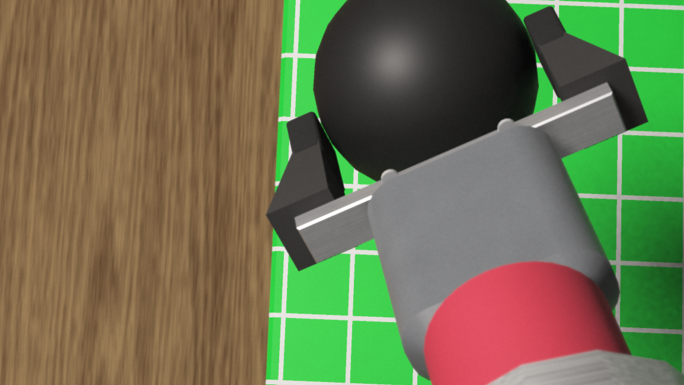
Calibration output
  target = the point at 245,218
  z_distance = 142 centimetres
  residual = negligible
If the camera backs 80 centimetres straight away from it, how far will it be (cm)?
222 centimetres

